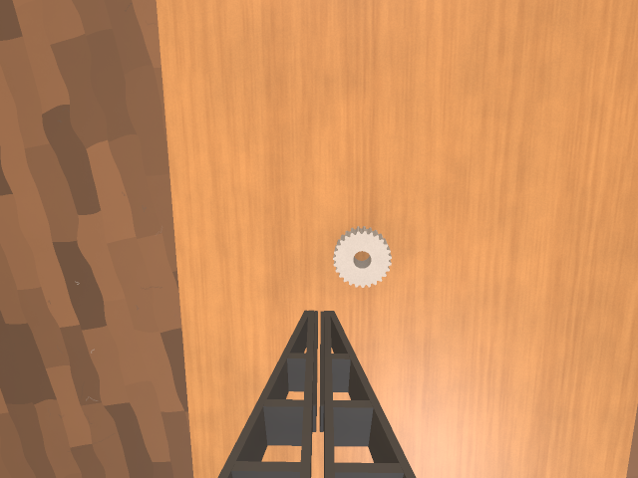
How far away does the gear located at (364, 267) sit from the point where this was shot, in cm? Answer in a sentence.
The camera is separated from the gear located at (364, 267) by 21.5 cm.
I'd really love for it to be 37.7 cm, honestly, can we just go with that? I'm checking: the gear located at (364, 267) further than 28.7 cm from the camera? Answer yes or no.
No.
